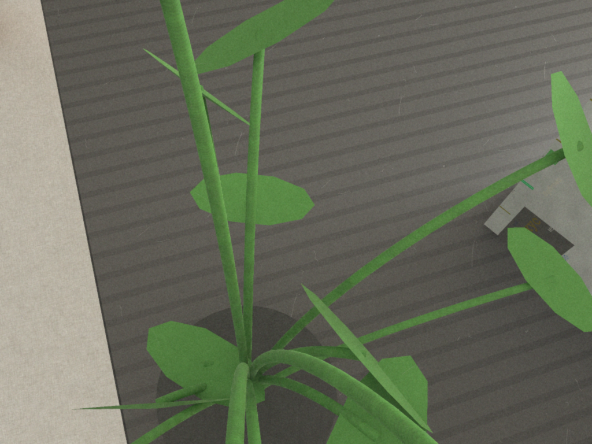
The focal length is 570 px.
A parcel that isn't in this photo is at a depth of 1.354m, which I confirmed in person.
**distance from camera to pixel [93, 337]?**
1.141m

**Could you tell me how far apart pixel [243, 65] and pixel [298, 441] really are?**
0.373m

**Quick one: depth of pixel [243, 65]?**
0.568m

